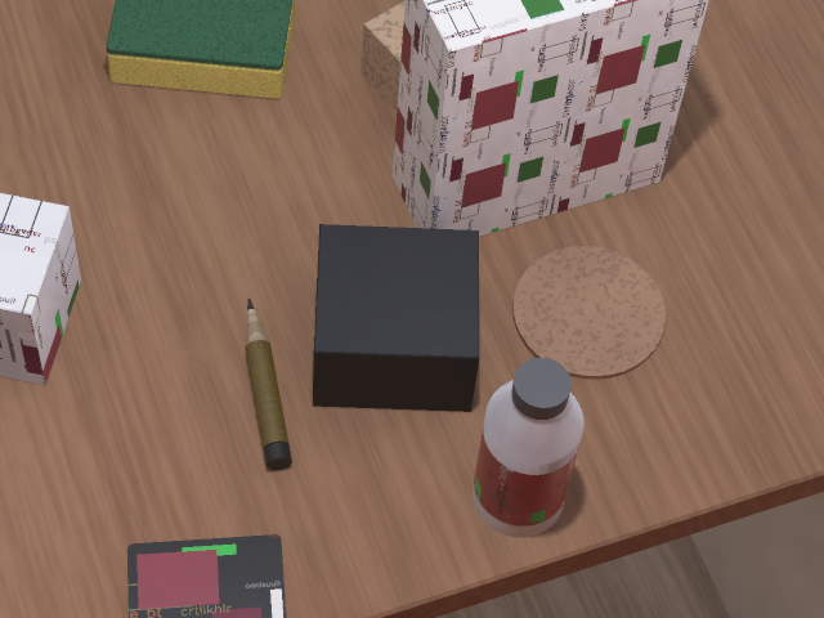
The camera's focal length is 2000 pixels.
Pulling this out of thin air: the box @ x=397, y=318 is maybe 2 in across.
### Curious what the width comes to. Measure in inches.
3.6

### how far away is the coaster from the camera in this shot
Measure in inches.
47.6

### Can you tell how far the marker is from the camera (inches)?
45.5

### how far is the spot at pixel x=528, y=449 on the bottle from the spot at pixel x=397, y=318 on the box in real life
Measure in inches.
5

